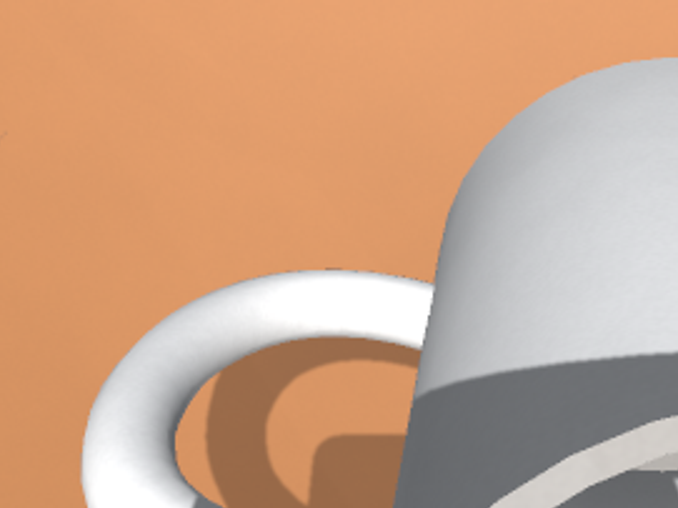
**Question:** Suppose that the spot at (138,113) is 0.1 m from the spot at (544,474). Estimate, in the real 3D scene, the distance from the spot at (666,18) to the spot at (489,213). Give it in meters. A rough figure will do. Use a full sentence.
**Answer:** In the real scene, the spot at (666,18) and the spot at (489,213) are separated by 0.04 m, point to point.

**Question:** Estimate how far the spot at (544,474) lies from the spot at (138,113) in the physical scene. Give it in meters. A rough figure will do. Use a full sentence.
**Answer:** In the real scene, the spot at (138,113) and the spot at (544,474) are separated by 0.1 m, point to point.

